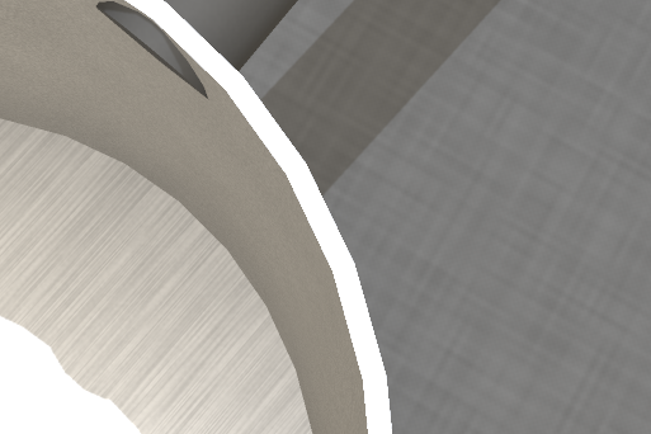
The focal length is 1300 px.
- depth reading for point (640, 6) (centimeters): 28.3
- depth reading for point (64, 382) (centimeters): 25.3
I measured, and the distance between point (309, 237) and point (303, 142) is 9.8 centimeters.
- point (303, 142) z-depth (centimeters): 27.1
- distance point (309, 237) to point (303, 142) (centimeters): 9.8
